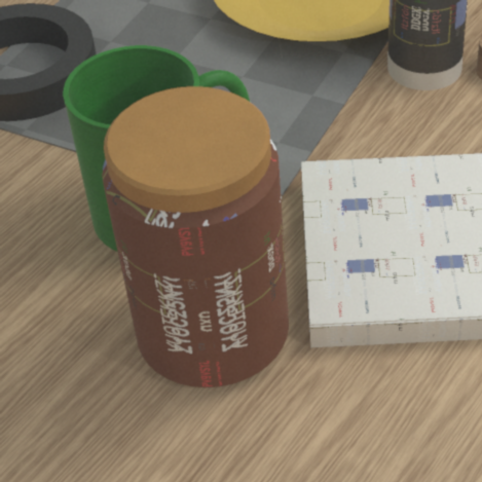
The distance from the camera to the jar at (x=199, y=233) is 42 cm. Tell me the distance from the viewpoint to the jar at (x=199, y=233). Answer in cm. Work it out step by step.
Distance = 42.0 cm (given)
So the depth is 42.0 cm.
